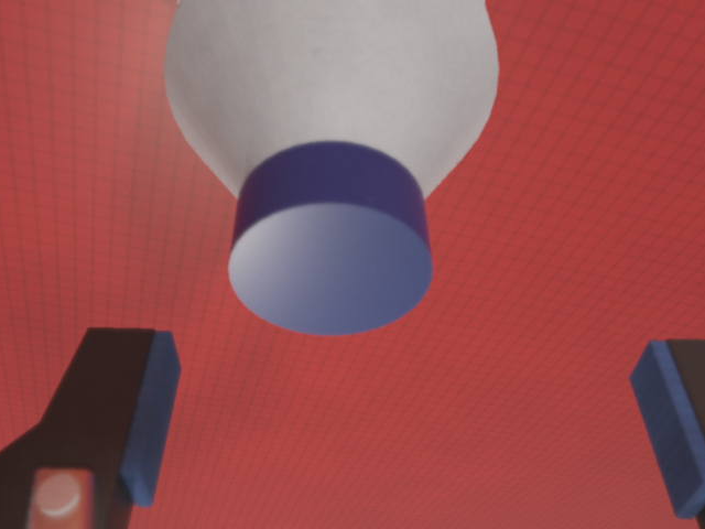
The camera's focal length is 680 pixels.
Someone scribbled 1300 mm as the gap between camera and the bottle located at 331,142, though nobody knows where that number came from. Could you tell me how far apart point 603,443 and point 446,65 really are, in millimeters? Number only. 422
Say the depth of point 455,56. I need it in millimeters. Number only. 113
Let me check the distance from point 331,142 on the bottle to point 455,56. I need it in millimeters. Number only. 31
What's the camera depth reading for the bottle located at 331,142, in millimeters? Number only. 97
